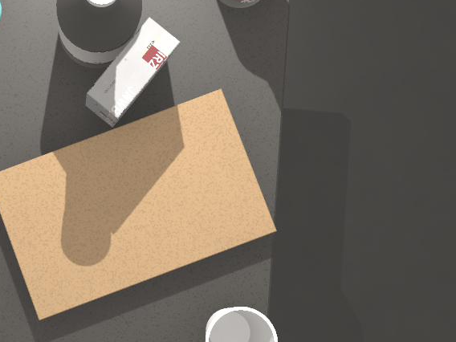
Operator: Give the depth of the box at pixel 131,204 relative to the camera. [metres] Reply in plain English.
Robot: The box at pixel 131,204 is at a depth of 1.29 m.
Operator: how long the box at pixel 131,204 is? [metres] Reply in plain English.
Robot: The longest visible dimension of the box at pixel 131,204 is 0.25 m.
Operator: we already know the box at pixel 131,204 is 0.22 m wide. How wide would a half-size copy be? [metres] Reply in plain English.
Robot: That comes to 0.11 m.
